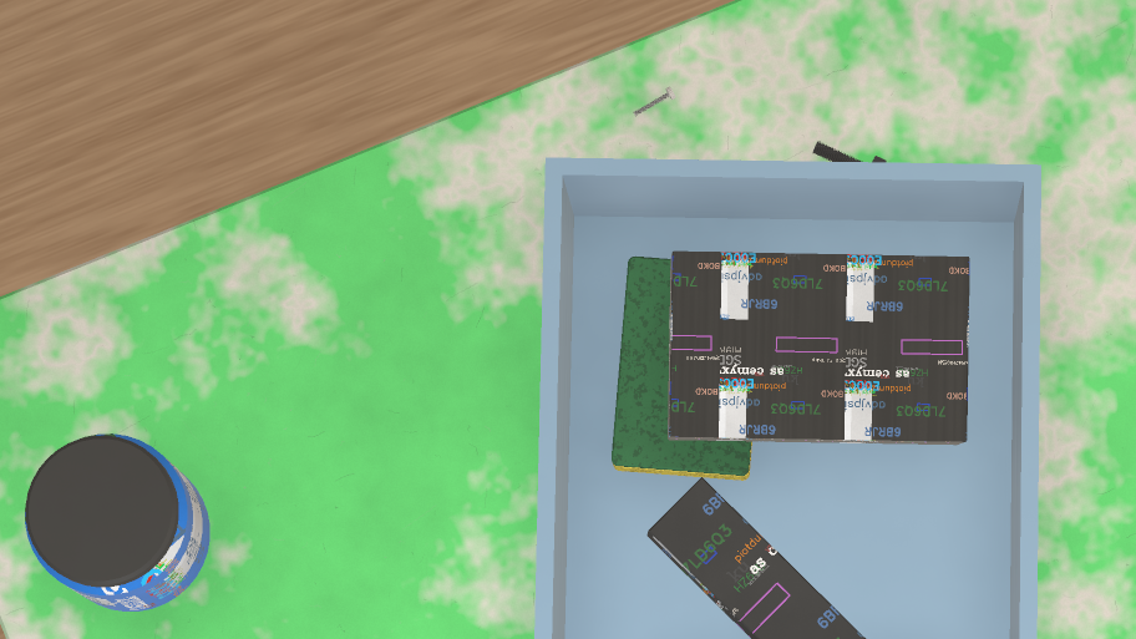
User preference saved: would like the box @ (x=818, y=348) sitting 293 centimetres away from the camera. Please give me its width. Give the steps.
Distance from the camera ~ 236.2 cm
Endpoints: (817, 441), (820, 254)
Size in pixels = sqrt((820 - 817)**2 + (441 - 254)**2) = 187 px
Focal length ~ 4470 px
Physical size = distance from the camera * size in pixels / focal length = 236.2 * 187 / 4470 = 9.9 cm
